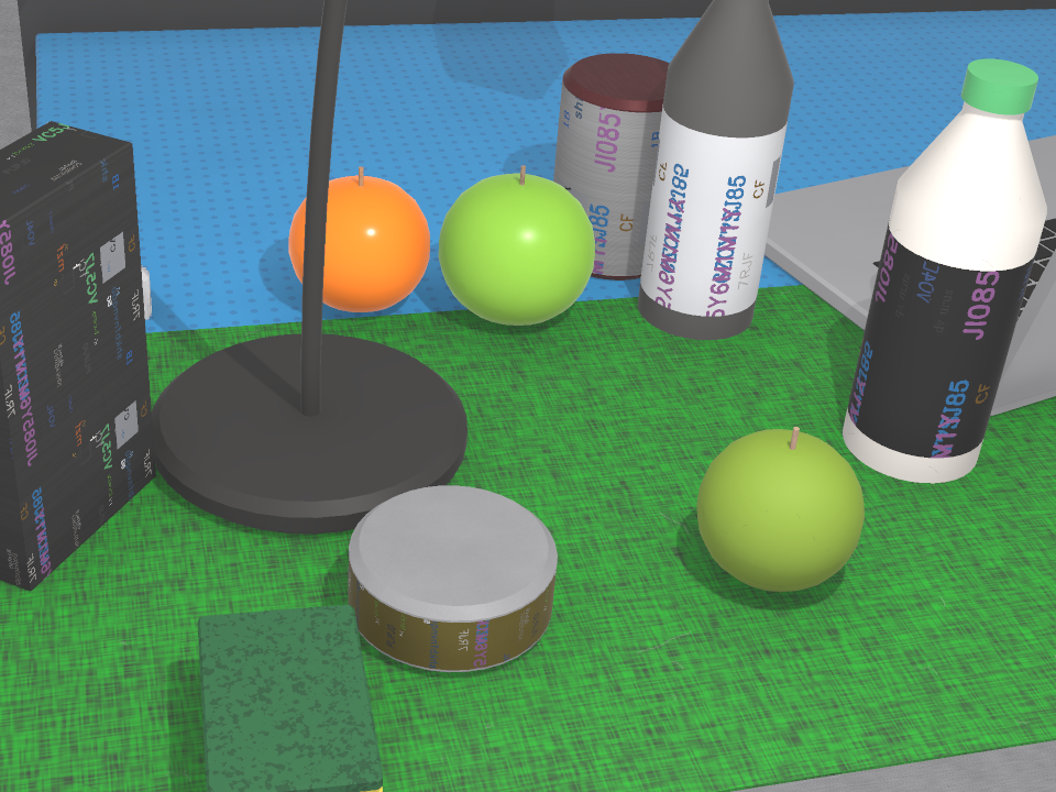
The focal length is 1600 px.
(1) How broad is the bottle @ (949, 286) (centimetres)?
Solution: roughly 6.6 centimetres
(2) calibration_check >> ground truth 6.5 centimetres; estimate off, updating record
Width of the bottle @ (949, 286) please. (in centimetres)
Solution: 6.5 centimetres
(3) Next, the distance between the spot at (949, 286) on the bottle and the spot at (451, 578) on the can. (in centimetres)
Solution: roughly 25.8 centimetres
